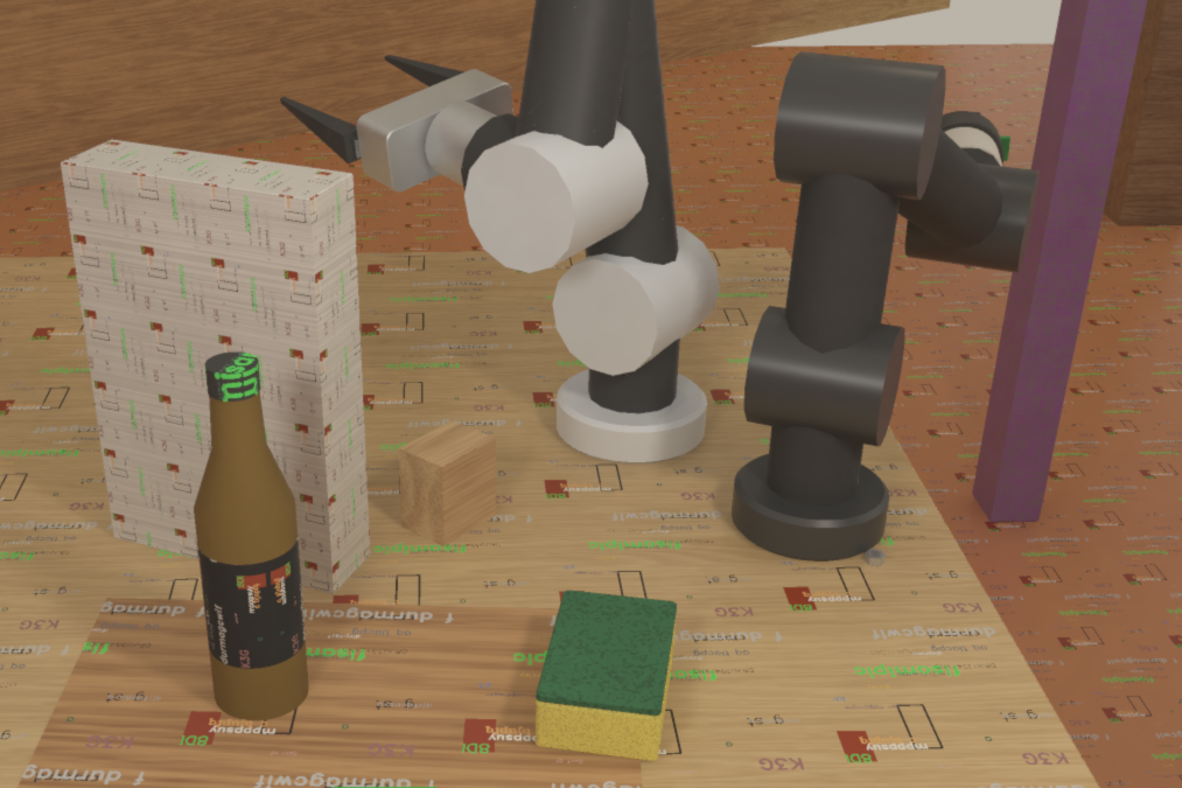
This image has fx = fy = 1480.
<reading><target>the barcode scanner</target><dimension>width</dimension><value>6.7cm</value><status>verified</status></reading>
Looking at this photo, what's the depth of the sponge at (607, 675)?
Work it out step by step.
Real size ≈ 7.5 cm
Edge pixels: (544, 666), (668, 682)
Size in pixels = sqrt((668 - 544)^2 + (682 - 666)^2) = 125 px
Depth = focal length * real size / size in pixels = 1480 * 7.5 / 125 = 88.8 cm
